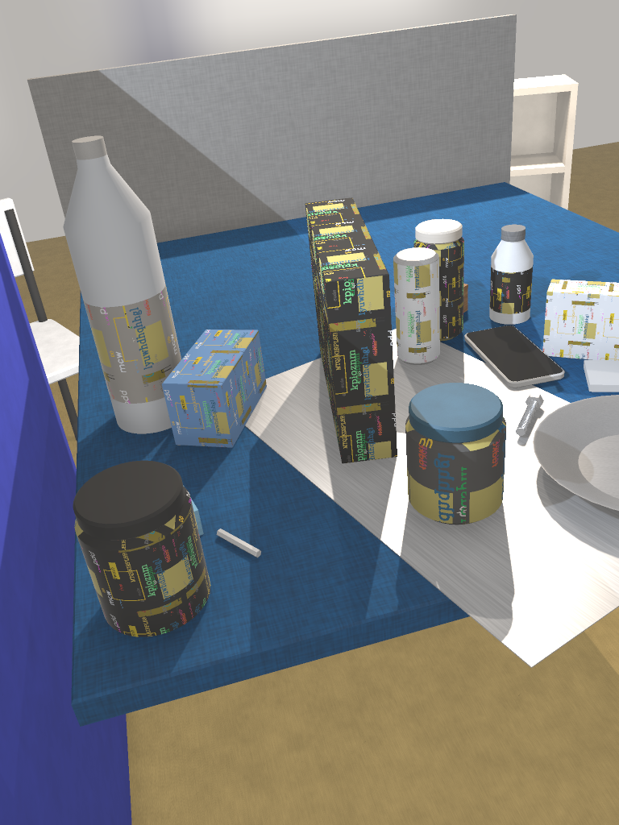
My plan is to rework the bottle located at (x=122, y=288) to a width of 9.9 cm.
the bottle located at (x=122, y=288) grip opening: 8.6 cm
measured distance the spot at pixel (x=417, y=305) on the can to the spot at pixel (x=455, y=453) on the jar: 30.5 cm
